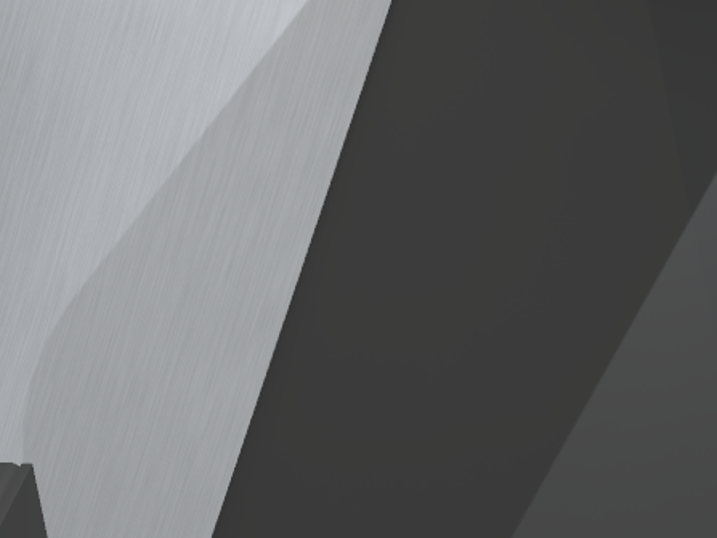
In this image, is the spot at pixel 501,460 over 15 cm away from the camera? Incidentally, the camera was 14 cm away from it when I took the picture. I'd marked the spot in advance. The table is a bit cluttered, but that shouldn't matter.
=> No.
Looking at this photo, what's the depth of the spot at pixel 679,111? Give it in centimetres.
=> 14 cm.
